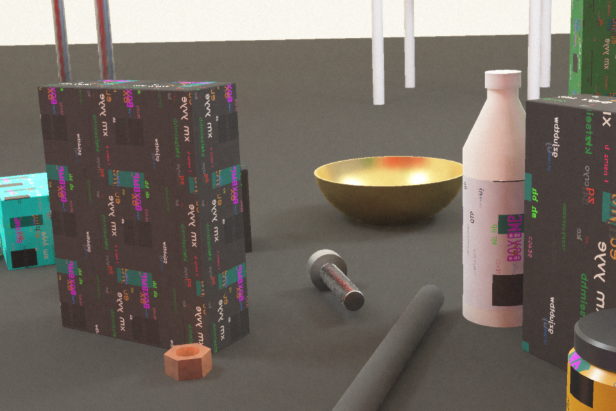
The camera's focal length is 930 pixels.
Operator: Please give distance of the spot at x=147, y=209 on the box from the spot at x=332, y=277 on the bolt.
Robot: about 20.1 cm
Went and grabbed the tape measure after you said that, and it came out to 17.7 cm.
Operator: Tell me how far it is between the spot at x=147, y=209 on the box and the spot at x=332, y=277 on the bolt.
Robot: 17.7 cm
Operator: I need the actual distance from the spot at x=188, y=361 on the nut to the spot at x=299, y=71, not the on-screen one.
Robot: about 236.6 cm
